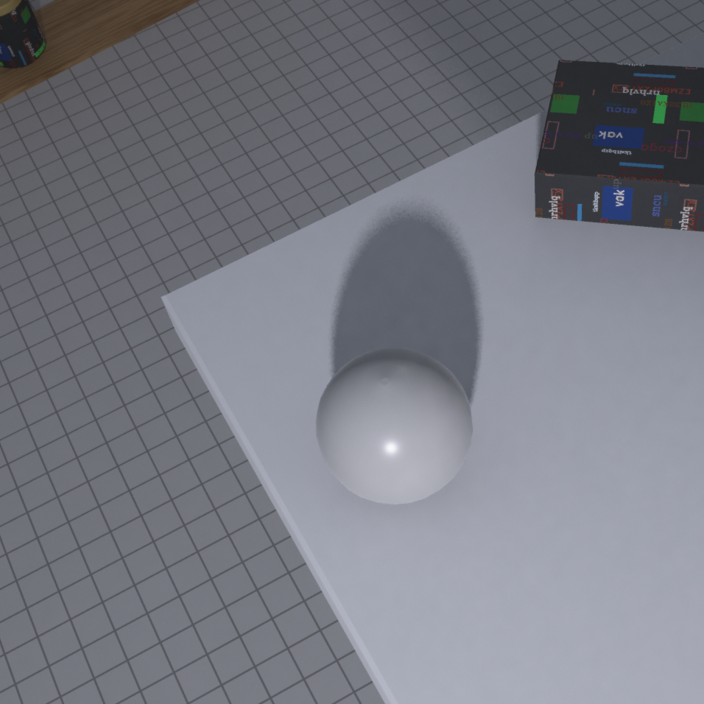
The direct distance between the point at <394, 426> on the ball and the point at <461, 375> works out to 8 centimetres.
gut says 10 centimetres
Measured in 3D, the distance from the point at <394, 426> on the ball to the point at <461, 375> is 8 centimetres.
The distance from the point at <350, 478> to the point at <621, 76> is 23 centimetres.
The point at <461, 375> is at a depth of 47 centimetres.
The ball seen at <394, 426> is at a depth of 40 centimetres.
